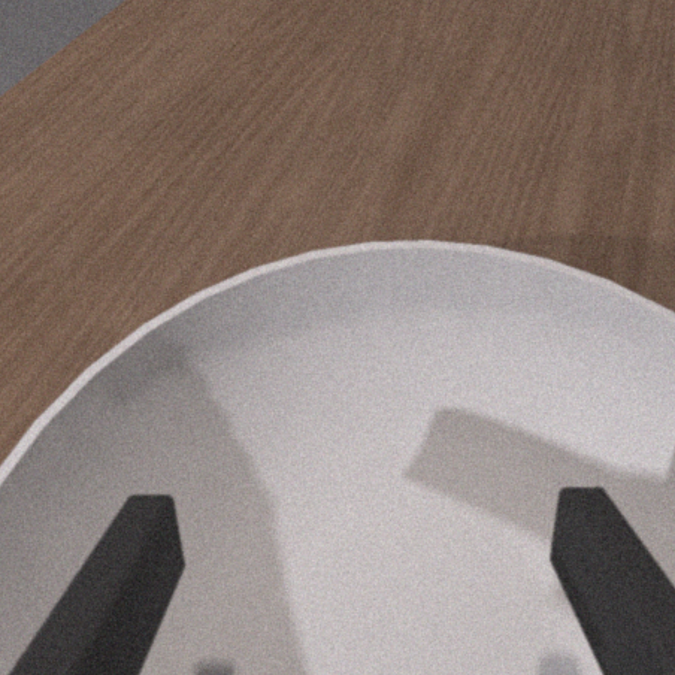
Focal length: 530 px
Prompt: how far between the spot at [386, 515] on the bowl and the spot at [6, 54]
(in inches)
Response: Around 109 inches.

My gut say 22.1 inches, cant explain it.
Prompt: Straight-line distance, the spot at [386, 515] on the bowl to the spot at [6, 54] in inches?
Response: Around 109 inches.

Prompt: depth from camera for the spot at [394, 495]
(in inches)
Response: Around 6.5 inches.

